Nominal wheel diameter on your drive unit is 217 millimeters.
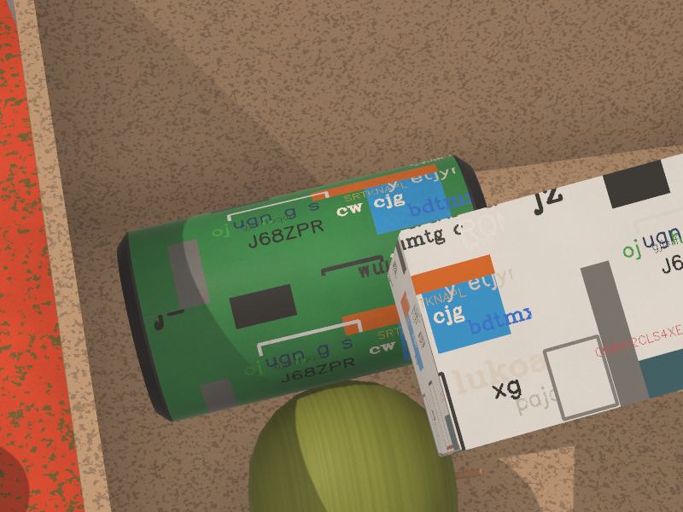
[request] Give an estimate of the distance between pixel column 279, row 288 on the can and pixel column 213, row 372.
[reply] 35 millimeters
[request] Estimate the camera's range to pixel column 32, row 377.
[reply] 726 millimeters
